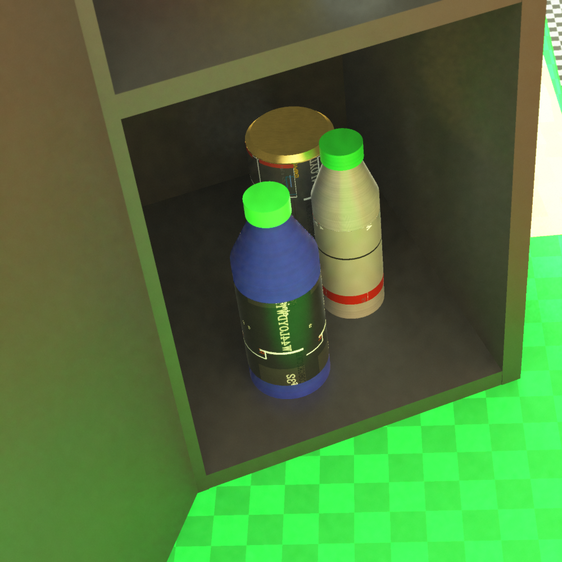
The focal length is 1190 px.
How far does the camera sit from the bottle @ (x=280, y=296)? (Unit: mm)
771
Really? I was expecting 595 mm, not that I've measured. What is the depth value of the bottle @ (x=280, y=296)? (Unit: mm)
771
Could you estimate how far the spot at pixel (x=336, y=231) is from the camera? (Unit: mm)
833
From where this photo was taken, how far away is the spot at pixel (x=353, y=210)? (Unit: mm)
820
